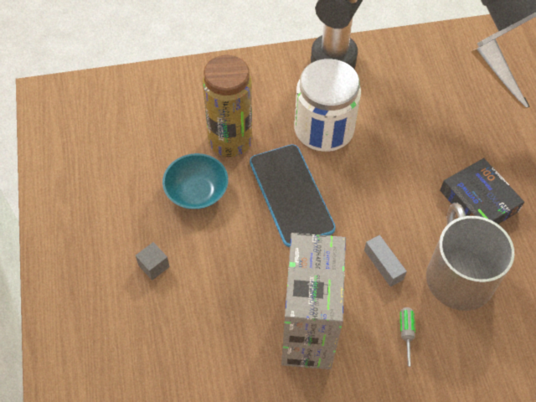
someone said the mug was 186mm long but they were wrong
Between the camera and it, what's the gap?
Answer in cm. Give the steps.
Real size ≈ 11.9 cm
Edge pixels: (446, 305), (488, 219)
Size in pixels = √((488 − 446)² + (305 − 219)²) = 96 px
Focal length ≈ 760 px
Depth = focal length × real size / size in pixels = 760 × 11.9 / 96 = 94.2 cm
